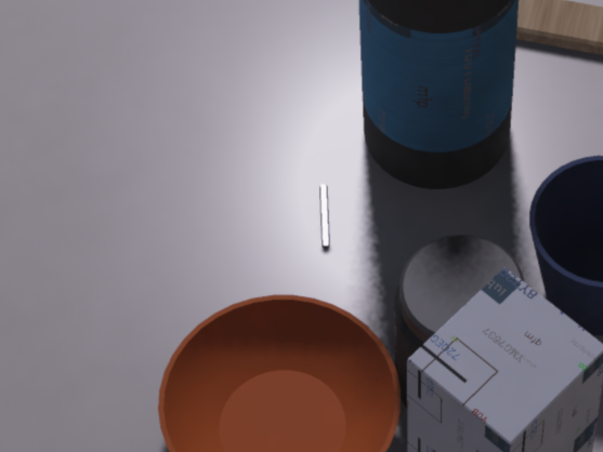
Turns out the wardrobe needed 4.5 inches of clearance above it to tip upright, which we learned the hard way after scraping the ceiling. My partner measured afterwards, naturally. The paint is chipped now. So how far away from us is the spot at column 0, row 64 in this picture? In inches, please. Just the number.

55.4

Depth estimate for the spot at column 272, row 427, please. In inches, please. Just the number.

49.9

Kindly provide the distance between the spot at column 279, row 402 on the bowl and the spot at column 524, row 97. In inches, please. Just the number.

9.9

